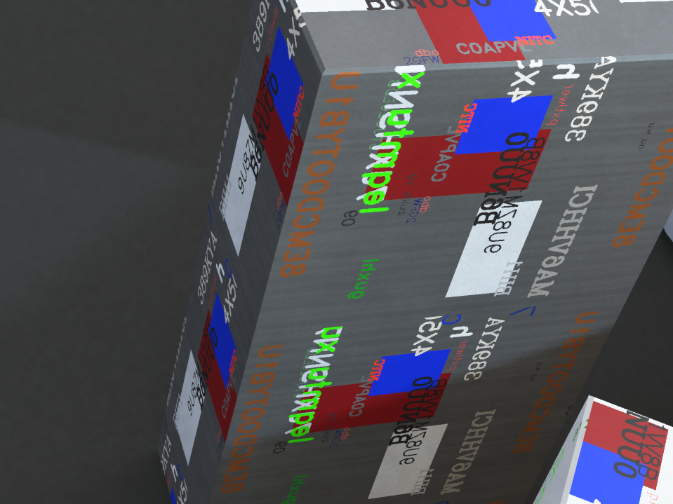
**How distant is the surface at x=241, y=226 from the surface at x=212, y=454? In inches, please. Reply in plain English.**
Roughly 2.6 in.

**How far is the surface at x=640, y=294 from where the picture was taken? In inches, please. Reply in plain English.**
20.4 in or so.

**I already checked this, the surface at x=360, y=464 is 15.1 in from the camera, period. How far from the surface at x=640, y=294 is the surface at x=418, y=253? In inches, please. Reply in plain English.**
7.5 in

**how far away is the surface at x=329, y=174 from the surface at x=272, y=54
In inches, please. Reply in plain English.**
I get 1 in.

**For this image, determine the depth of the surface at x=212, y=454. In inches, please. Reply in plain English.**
14.6 in from the camera.

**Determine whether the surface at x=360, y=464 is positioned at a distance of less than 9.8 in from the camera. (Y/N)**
N

